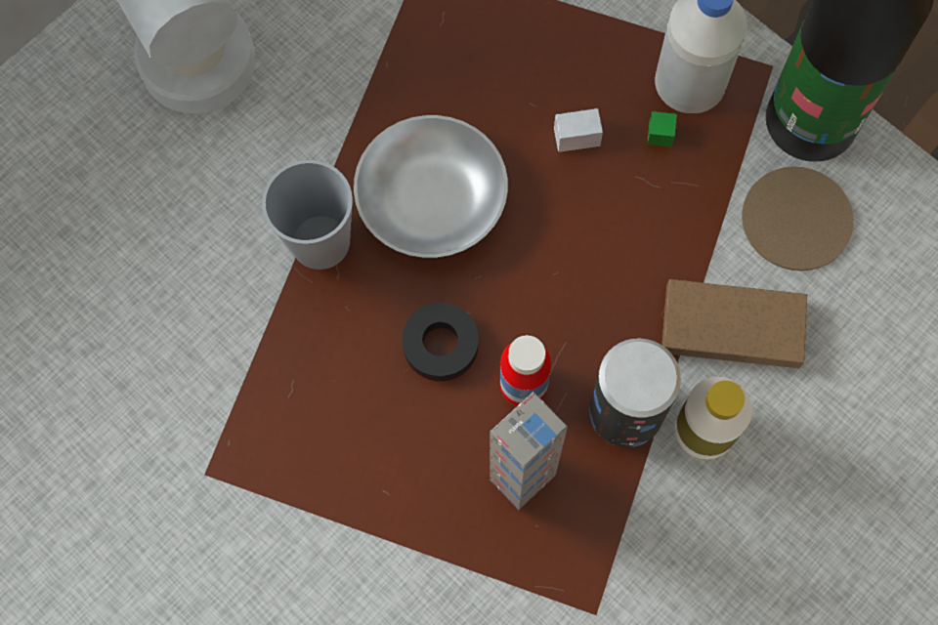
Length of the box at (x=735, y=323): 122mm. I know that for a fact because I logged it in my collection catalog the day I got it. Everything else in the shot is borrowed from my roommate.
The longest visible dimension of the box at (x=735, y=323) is 122mm.
